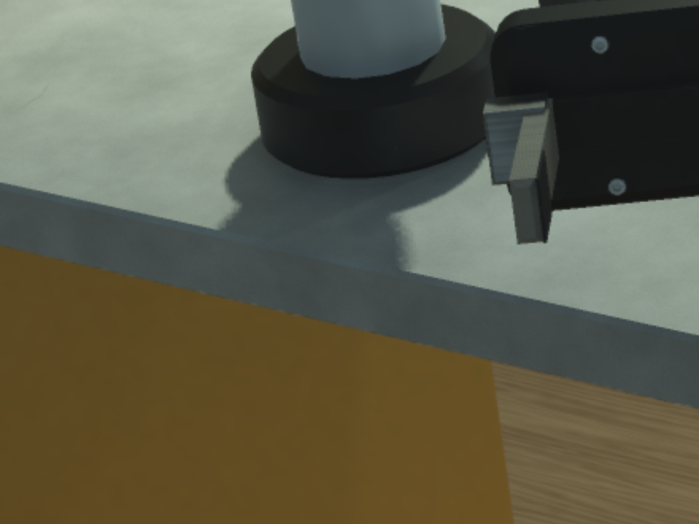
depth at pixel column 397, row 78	4.4 ft
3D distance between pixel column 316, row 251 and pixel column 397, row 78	0.3 ft
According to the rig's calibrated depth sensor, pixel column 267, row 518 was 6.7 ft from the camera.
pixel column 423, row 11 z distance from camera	4.6 ft
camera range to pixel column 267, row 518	6.7 ft
